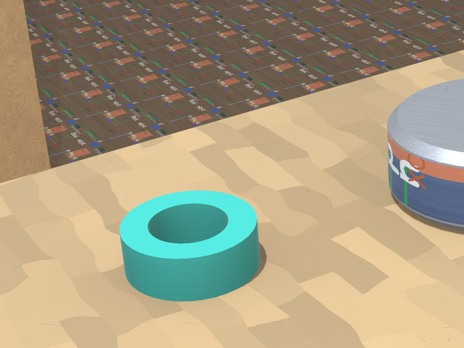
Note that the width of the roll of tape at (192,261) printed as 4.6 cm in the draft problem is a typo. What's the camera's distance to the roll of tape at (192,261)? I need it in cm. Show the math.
Real size ~ 5.3 cm
Edge pixels: (122, 253), (258, 238)
Apparent size = sqrt((258 - 122)**2 + (253 - 238)**2) = 137 px
Focal length ~ 1200 px
Distance = focal length * real size / apparent size = 1200 * 5.3 / 137 = 46.4 cm
